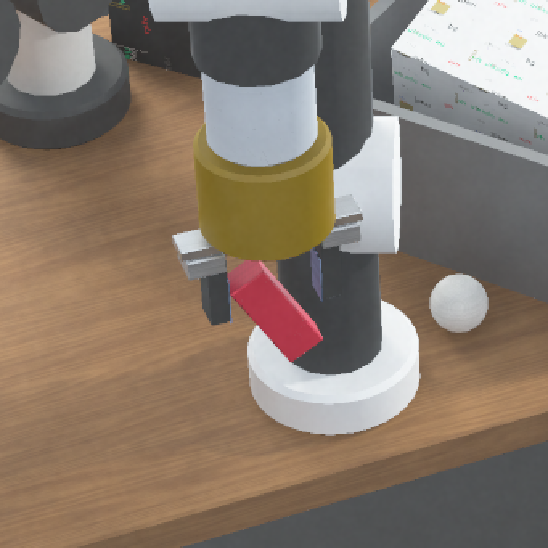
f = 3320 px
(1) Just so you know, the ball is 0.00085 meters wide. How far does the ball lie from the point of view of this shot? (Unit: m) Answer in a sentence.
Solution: It's 2.25 meters away.
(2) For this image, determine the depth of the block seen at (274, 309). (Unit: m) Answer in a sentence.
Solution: The block seen at (274, 309) sits about 1.79 meters away.
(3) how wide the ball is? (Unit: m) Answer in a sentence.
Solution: I think there's been a mix-up: it looks like 0.04 meters, not 0.00085 meters.
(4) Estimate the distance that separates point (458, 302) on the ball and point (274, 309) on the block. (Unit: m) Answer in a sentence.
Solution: They're about 0.47 meters apart.
